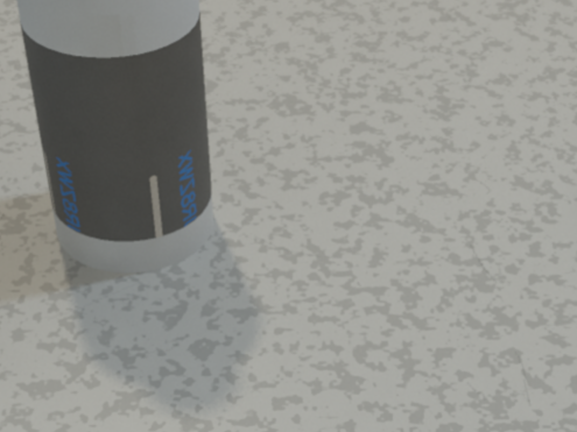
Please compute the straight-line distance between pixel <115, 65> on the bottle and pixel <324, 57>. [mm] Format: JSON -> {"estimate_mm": 195}
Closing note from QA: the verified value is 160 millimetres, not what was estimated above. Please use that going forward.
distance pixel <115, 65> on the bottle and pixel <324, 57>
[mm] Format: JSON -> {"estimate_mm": 160}
